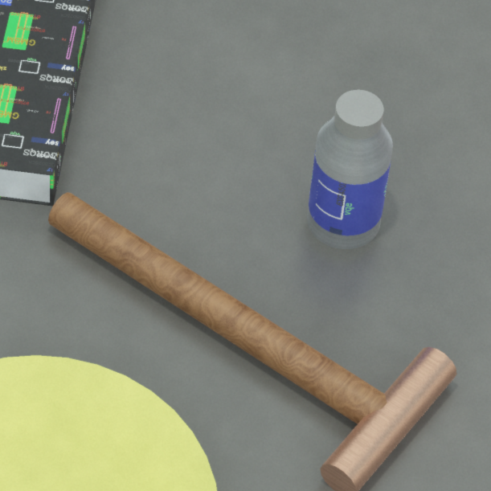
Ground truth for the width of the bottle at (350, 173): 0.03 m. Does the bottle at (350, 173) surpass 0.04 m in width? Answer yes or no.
No
